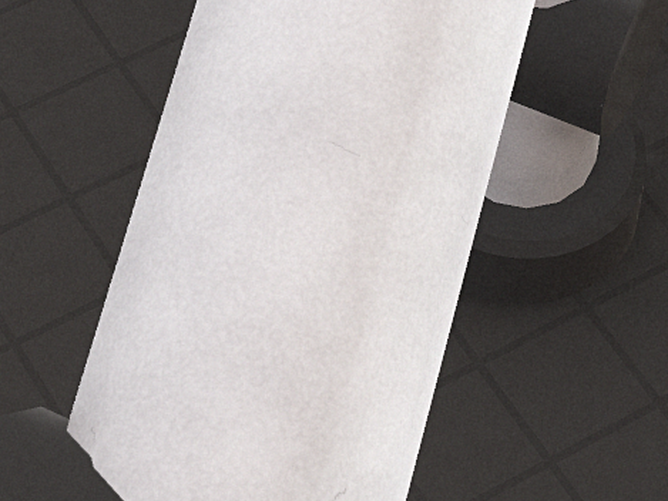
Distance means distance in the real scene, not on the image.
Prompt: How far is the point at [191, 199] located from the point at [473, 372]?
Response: about 47.8 centimetres

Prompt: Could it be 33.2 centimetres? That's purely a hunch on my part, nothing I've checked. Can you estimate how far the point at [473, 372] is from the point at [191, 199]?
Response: about 47.8 centimetres

